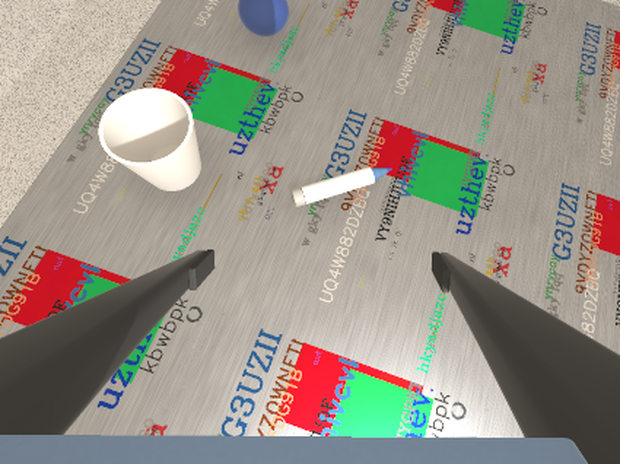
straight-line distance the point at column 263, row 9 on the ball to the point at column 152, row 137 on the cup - 0.178 m
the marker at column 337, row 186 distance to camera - 0.427 m
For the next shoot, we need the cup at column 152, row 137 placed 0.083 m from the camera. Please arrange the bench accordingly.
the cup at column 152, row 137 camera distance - 0.433 m
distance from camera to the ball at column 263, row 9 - 0.45 m
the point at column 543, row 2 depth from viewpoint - 0.52 m
